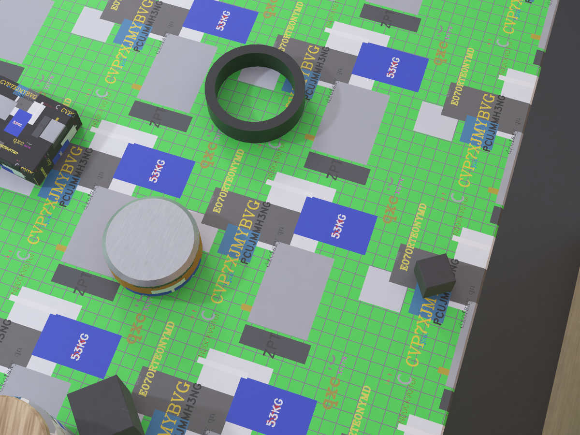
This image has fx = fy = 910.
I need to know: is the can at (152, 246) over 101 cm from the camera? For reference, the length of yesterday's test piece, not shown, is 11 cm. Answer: No.
